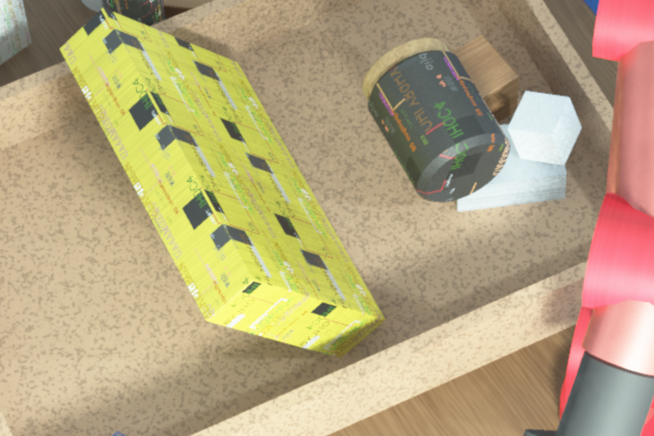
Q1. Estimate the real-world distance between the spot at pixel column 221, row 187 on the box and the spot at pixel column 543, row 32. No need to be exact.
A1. 0.4 metres

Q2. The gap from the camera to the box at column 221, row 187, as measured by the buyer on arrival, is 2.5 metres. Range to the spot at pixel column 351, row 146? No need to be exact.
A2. 2.7 metres

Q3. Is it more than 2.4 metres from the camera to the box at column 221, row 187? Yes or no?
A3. yes

